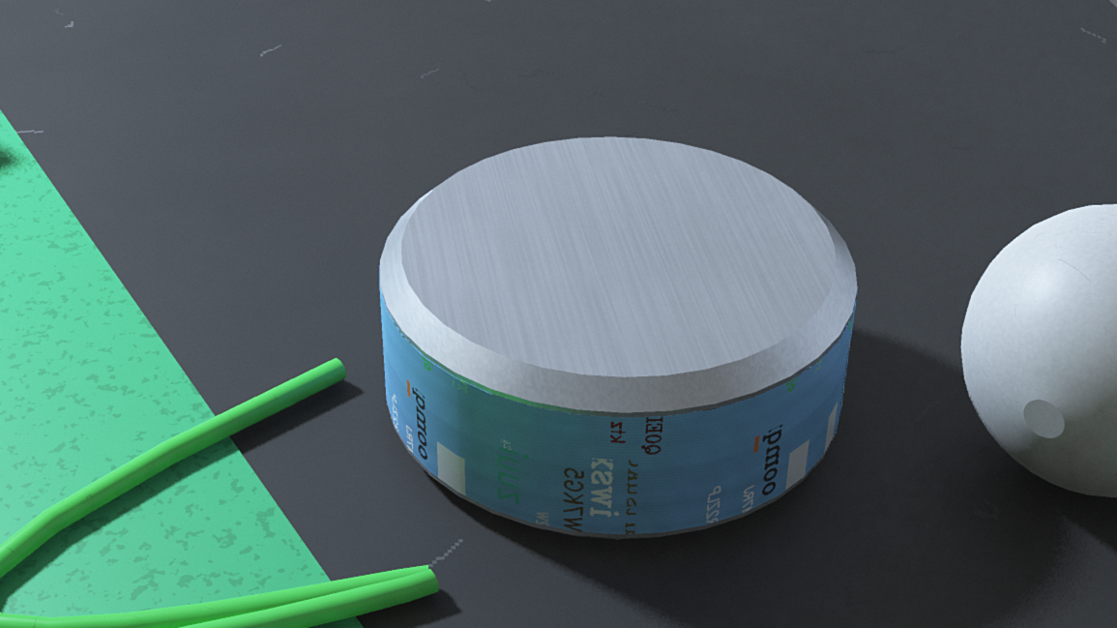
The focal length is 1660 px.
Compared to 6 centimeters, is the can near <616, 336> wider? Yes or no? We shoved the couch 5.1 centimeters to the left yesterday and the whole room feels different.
yes

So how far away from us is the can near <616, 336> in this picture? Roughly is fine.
roughly 27 centimeters

